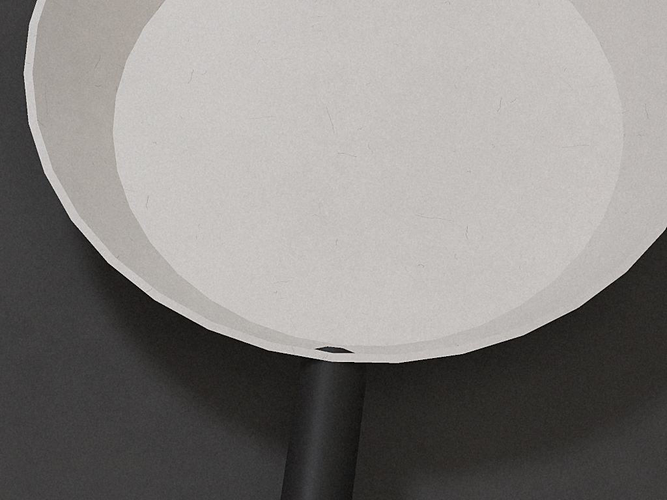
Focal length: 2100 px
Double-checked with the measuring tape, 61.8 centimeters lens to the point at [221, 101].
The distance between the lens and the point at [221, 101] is 61.8 centimeters.
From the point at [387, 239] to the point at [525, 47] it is 7.9 centimeters.
